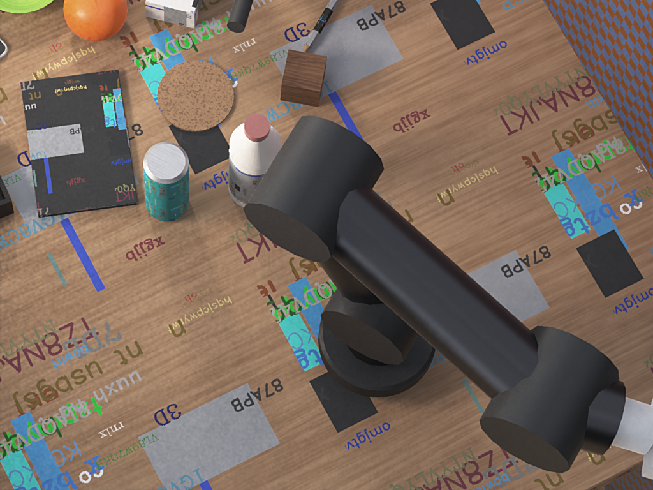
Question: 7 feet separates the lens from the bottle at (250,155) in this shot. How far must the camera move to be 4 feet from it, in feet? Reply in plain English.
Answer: That comes to 3 feet.

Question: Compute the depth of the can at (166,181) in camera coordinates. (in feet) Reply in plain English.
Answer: The depth is 7 feet.

